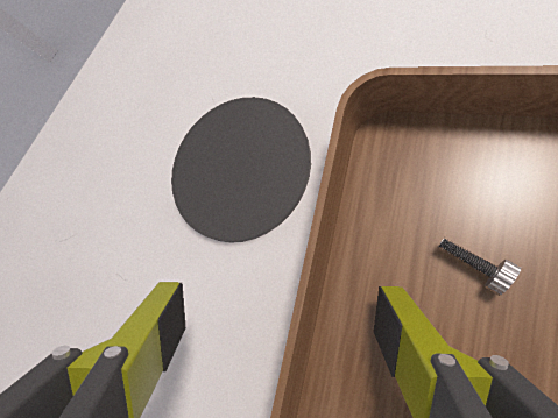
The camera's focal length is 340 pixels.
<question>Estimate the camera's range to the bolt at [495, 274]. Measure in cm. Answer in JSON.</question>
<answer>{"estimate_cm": 14}</answer>
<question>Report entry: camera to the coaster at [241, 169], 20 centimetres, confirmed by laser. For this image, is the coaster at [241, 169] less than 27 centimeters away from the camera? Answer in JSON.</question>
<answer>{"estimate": true}</answer>
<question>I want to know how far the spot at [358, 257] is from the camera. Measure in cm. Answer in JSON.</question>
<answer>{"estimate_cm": 16.7}</answer>
